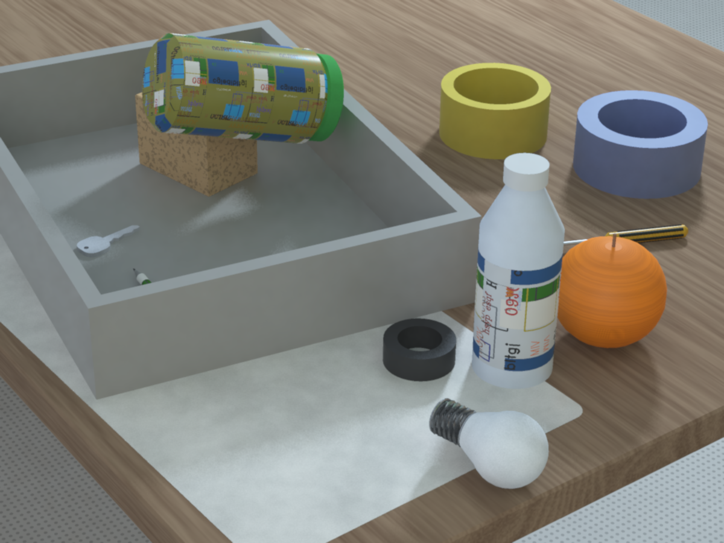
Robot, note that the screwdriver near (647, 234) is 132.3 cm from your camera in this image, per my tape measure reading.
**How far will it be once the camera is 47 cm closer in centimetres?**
85.3

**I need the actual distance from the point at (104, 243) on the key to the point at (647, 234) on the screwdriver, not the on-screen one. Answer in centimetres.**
43.3

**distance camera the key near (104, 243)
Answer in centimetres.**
130.4

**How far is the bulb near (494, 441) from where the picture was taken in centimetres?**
103.5

